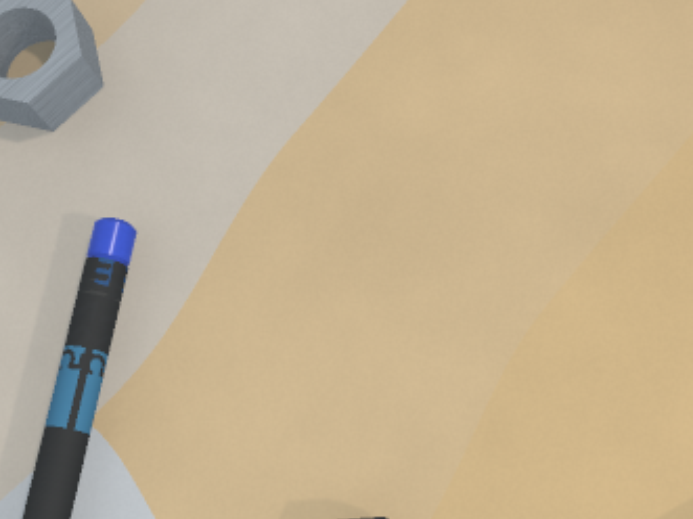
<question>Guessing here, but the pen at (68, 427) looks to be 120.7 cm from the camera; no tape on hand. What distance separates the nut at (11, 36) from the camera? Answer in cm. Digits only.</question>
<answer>24.9</answer>
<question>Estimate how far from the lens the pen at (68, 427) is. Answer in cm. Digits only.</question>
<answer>21.4</answer>
